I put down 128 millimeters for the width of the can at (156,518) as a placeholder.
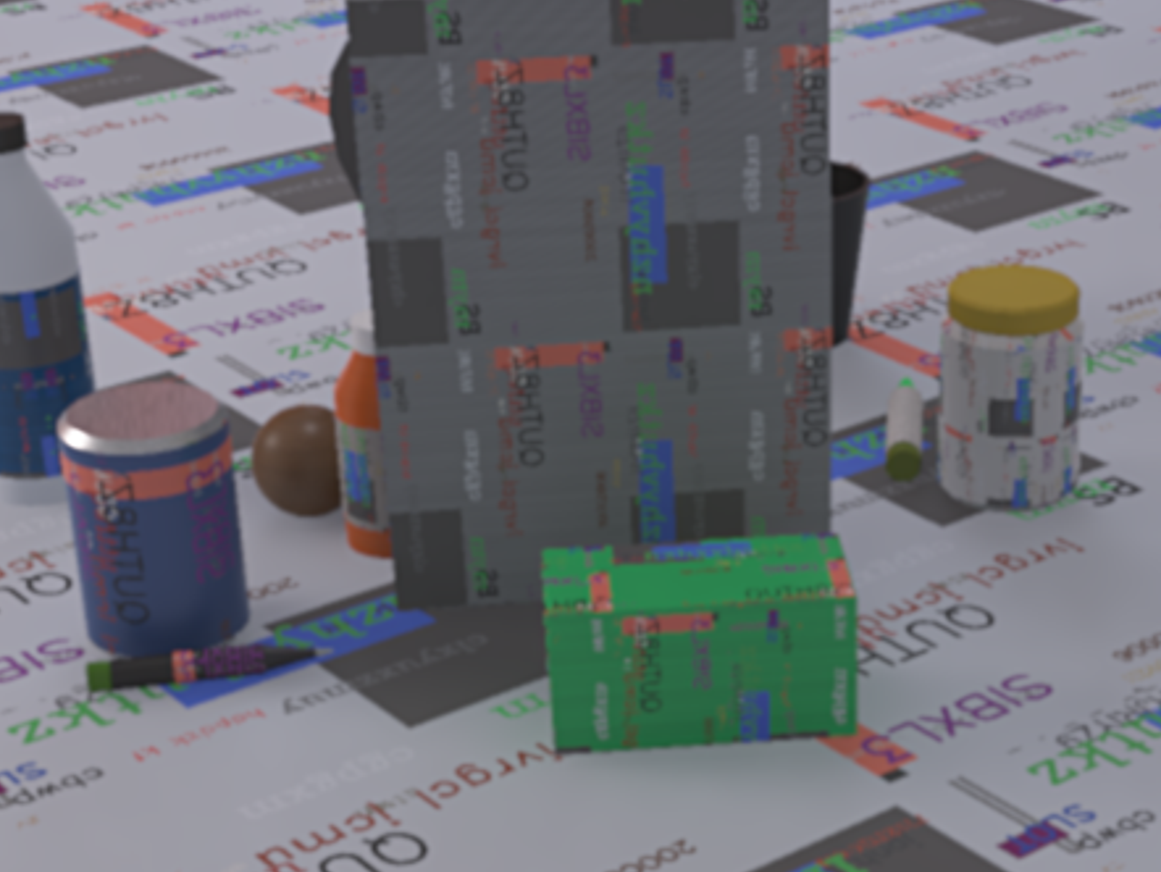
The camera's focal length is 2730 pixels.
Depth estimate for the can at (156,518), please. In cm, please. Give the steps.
True span ~ 7.3 cm
Endpoints: (71, 527), (238, 508)
Apparent span = sqrt((238 - 71)**2 + (527 - 508)**2) = 168 px
Depth = focal length * true span / apparent span = 2730 * 7.3 / 168 = 118.6 cm
